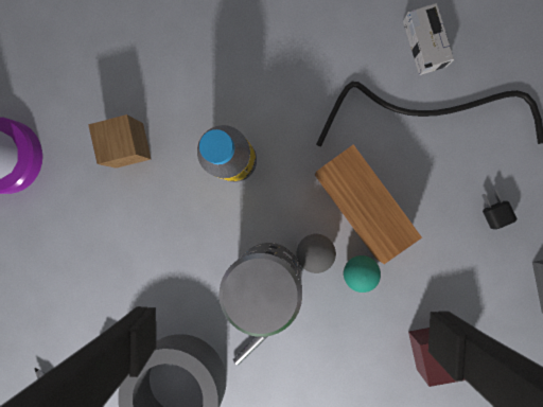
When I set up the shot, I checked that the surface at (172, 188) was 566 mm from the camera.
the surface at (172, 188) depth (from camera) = 566 mm
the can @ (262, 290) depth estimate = 421 mm
